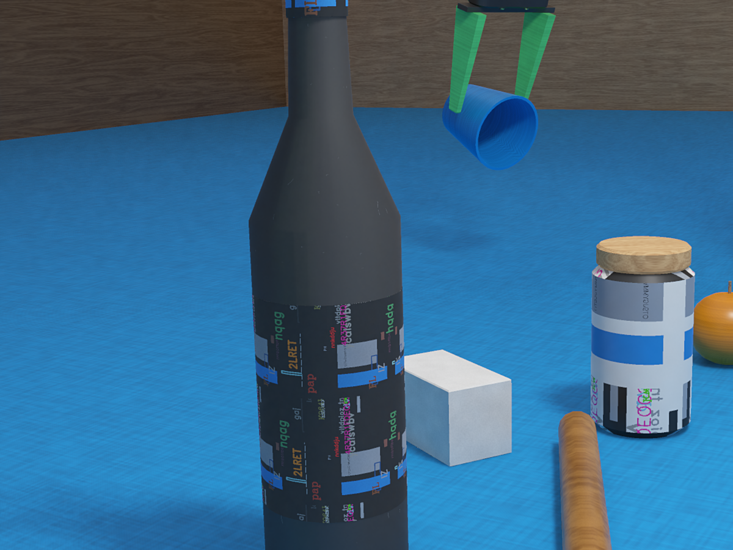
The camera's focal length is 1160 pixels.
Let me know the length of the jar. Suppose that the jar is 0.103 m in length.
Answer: 0.103 m.
